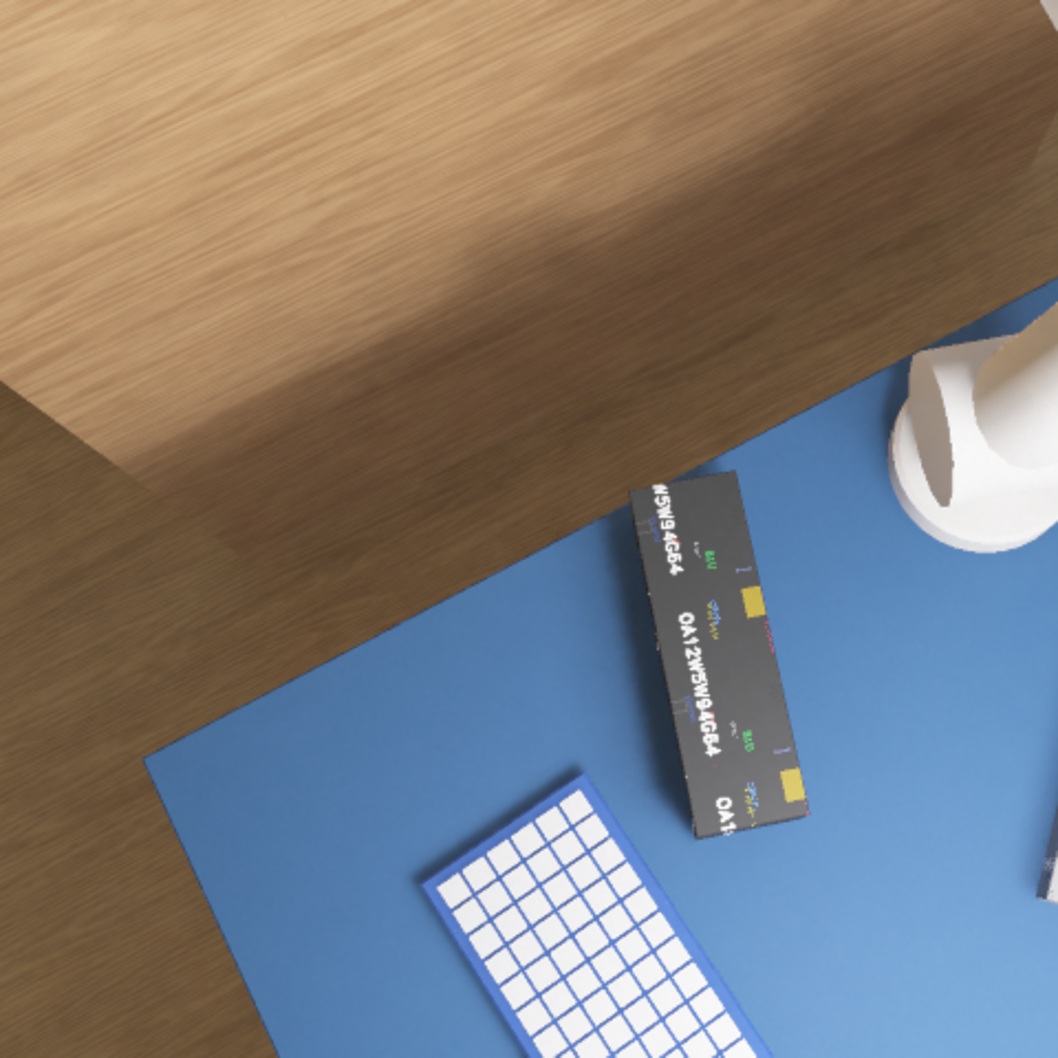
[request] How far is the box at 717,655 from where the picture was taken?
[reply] Roughly 92.4 centimetres.
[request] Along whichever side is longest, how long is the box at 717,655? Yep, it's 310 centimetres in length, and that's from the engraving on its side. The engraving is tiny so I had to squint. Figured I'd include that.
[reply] About 22.6 centimetres, going by the photo. Is 310 centimetres a typo?
